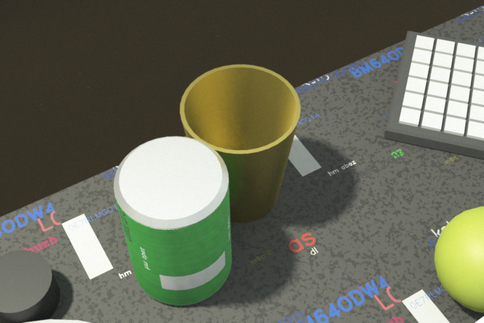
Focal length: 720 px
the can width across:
7.1 cm
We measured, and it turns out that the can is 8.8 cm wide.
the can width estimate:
8.8 cm
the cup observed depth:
70.8 cm
